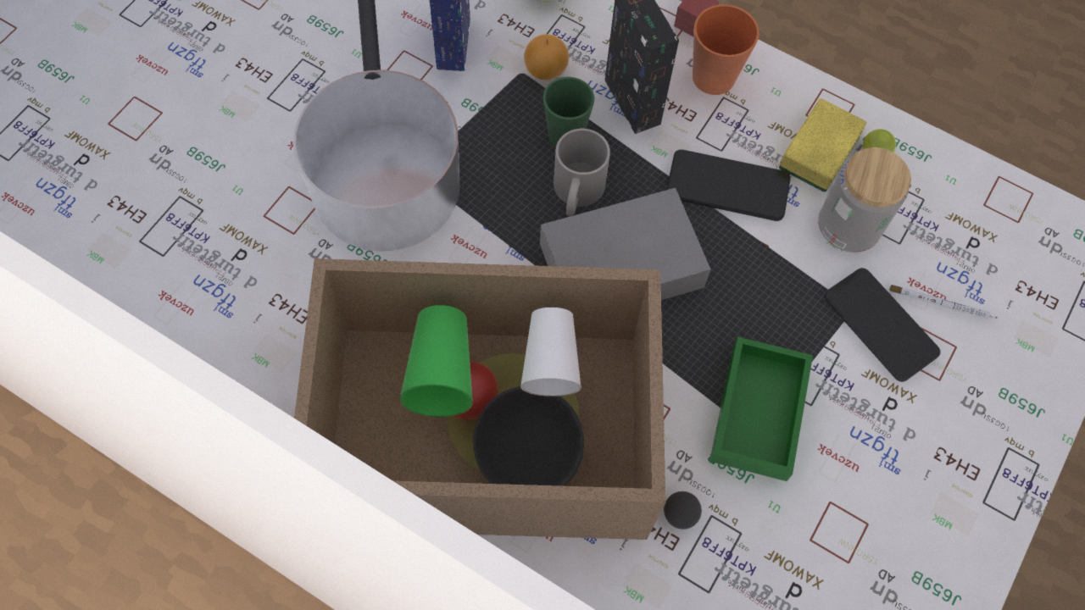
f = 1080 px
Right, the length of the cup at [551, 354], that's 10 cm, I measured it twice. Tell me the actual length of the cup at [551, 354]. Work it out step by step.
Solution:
Actual size = 10.0 cm (from the question)
Answer: 10.0 cm
